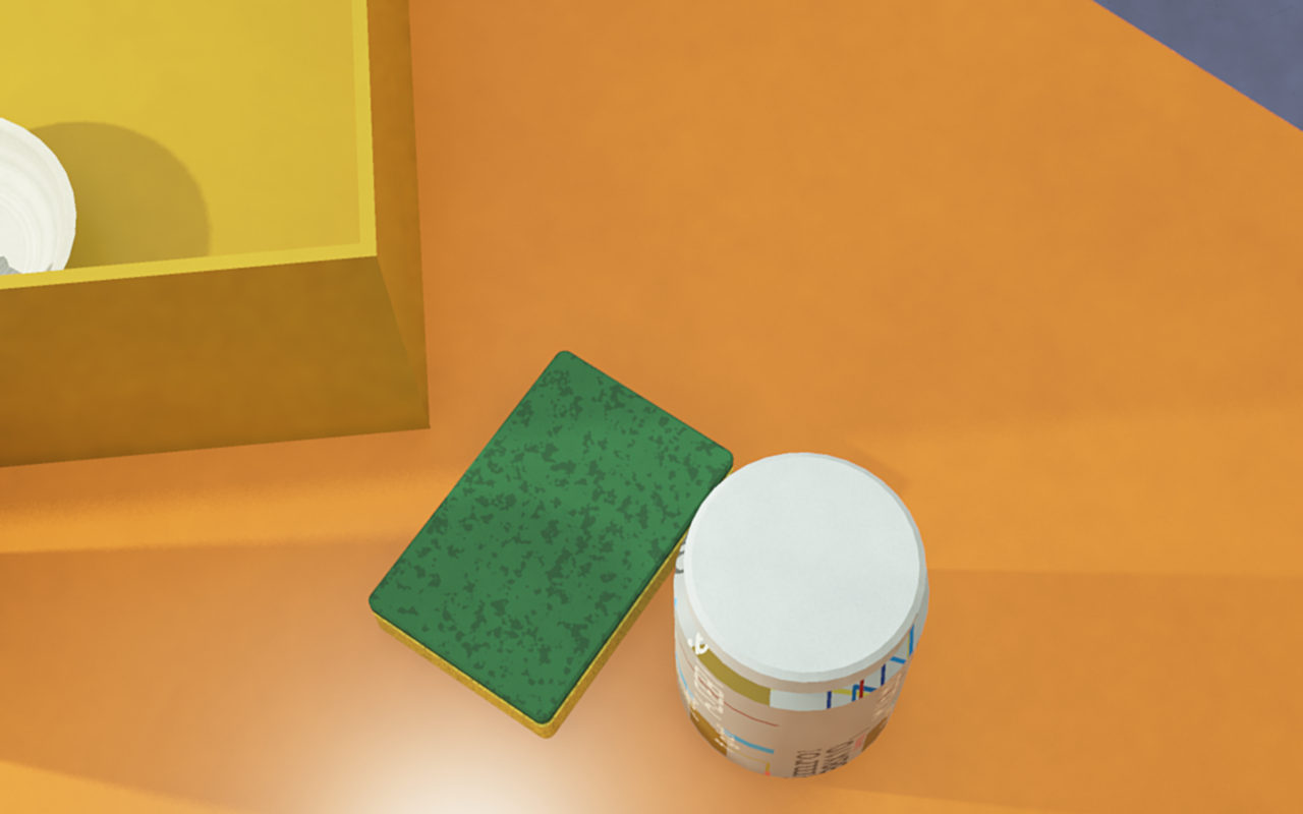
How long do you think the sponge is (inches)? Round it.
4
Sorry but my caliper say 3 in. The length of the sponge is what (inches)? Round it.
3
